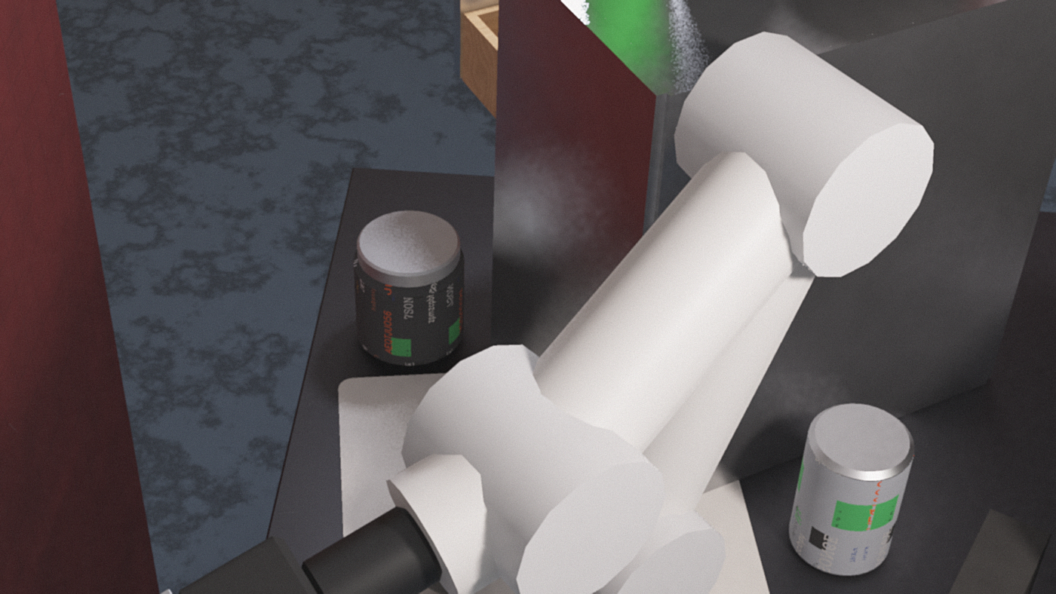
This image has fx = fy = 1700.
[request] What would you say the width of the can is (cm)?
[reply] Edge to edge, the can spans 7.2cm.
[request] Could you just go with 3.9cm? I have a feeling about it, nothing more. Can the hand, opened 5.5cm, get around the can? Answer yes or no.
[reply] No
